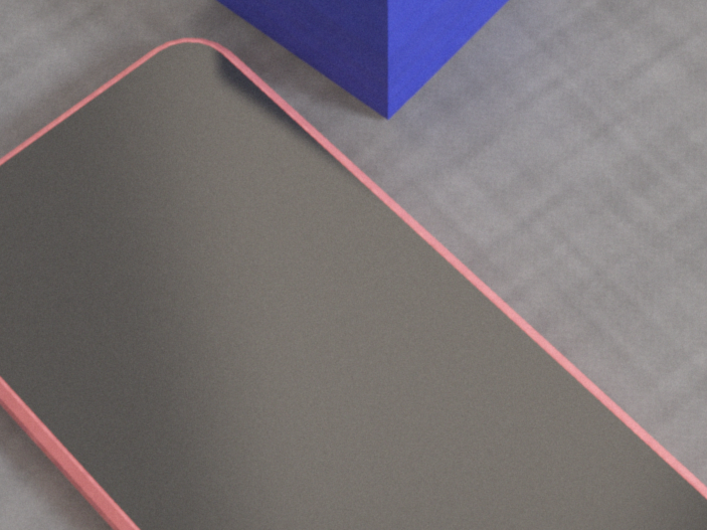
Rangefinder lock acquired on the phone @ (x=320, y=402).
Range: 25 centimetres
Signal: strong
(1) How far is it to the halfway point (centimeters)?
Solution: It works out to 12.5 centimeters.
